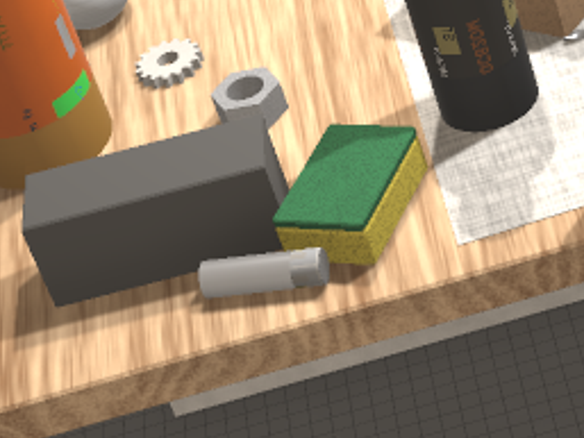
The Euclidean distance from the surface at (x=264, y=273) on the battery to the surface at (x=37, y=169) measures 0.7 feet.
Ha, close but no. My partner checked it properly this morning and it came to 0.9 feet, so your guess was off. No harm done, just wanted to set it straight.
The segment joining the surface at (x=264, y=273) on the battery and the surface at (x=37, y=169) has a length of 0.9 feet.
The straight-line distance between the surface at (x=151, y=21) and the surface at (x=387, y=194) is 1.3 feet.
